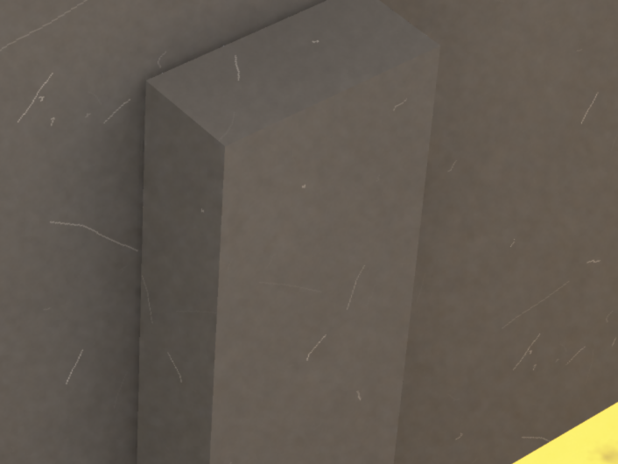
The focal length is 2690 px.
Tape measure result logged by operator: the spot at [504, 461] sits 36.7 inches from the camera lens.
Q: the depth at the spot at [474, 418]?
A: About 35.5 inches.
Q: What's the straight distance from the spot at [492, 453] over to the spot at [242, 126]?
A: About 10.9 inches.
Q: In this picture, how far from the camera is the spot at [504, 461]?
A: 36.7 inches.
